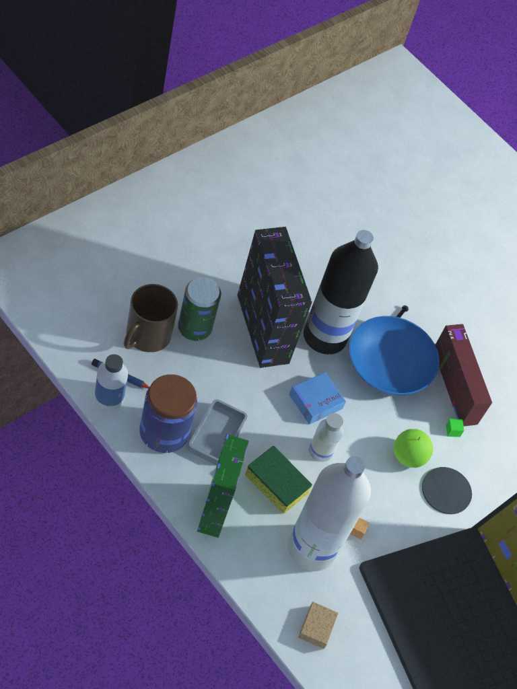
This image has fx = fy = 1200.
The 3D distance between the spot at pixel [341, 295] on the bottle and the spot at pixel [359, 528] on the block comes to 1.4 ft.
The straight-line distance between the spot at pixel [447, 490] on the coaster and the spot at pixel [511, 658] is 1 ft.
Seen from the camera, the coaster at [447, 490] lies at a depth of 7.2 ft.
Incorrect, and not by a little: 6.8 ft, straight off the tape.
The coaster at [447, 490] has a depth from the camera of 6.8 ft.
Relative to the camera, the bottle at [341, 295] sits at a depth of 6.7 ft.
